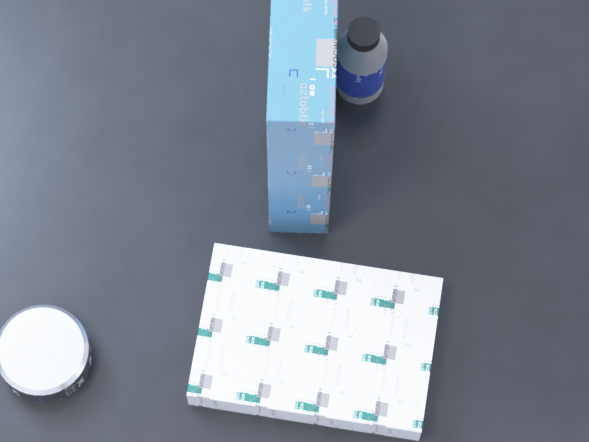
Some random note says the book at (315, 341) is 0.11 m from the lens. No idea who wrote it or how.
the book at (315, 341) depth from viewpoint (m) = 1.68
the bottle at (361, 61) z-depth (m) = 1.71
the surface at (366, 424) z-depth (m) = 1.66
